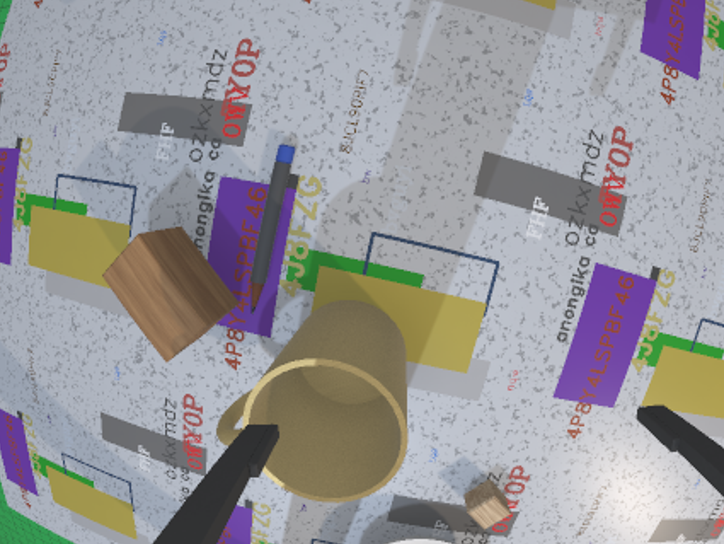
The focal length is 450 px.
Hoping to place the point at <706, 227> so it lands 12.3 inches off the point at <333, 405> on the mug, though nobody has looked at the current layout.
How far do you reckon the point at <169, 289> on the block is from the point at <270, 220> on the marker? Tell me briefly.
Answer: approx 3 inches
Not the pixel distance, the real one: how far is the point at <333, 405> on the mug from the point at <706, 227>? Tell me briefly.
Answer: Roughly 12 inches.
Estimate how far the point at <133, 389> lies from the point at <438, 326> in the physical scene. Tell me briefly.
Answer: ~9.8 inches
